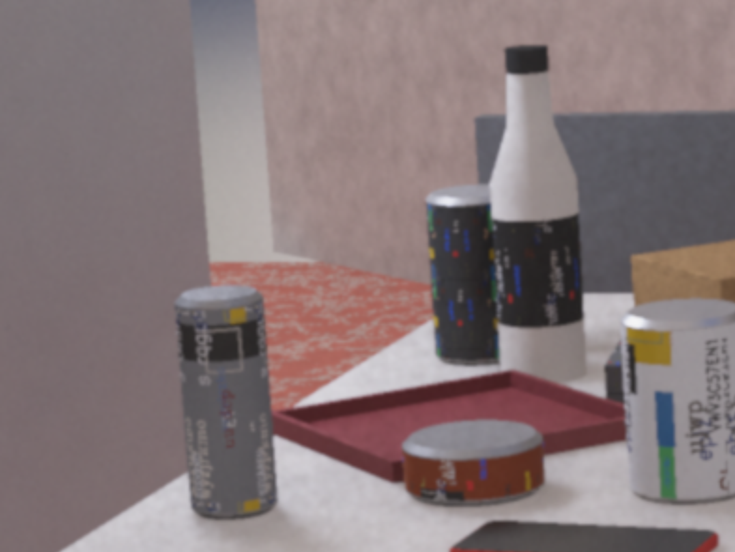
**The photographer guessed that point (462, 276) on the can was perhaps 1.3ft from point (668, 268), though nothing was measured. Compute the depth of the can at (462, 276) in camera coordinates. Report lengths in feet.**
around 7.6ft

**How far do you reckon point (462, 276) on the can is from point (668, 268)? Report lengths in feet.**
around 0.5ft

